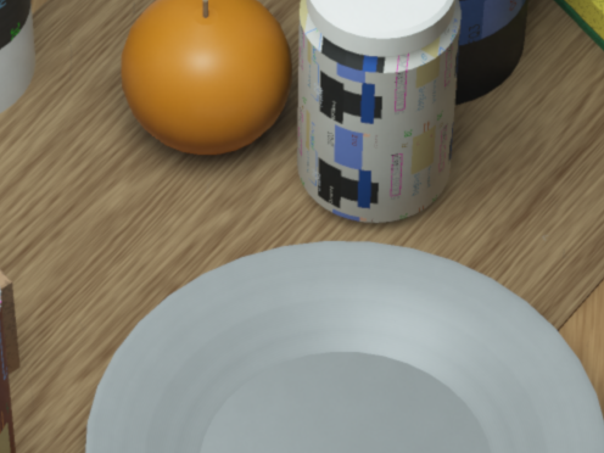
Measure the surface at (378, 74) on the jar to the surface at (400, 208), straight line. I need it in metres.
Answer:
Straight line: 0.09 m.
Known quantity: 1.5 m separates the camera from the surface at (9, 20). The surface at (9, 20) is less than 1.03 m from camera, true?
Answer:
no
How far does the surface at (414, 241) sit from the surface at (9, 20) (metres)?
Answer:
I get 0.21 m.
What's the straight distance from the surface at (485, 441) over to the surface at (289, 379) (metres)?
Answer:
0.09 m
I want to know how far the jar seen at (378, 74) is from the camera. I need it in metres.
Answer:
1.42 m from the camera.
